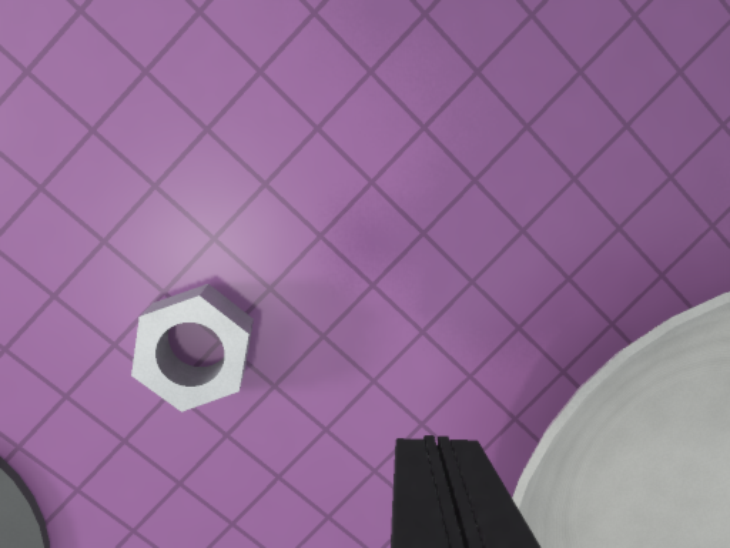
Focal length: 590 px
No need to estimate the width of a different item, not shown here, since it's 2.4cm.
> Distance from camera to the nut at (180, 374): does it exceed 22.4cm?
no
